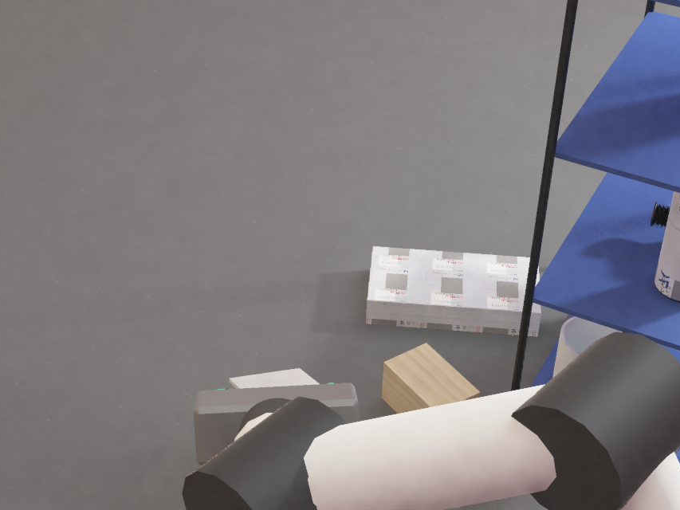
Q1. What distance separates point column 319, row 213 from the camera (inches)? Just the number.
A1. 63.4

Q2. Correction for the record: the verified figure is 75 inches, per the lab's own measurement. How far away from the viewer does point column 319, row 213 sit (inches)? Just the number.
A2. 75

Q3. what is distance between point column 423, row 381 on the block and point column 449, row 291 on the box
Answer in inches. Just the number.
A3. 7.7

